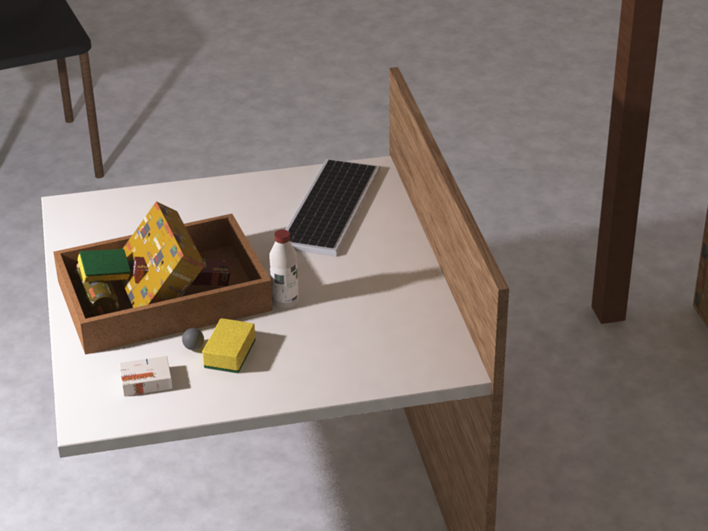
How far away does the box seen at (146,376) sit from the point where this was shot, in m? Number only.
2.75
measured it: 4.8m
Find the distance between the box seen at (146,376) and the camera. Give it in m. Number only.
4.8
